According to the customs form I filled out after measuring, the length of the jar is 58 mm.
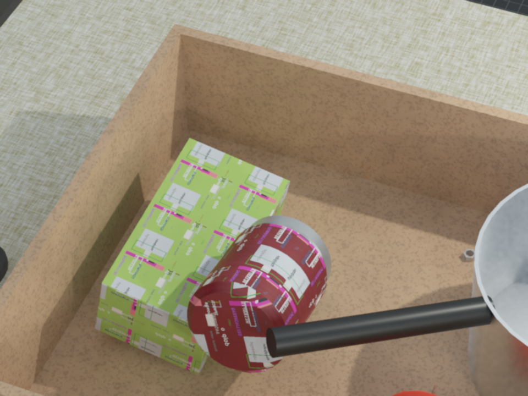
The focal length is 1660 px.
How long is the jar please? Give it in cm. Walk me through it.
Physical size ≈ 5.8 cm (given)
Answer: 5.8 cm
